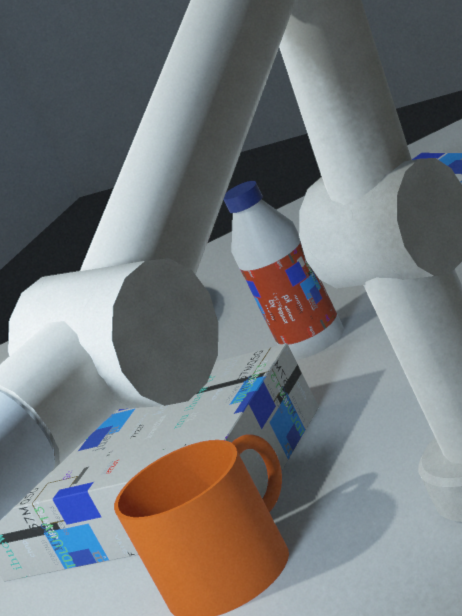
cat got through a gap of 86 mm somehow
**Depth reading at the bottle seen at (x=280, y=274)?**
The depth is 1454 mm.

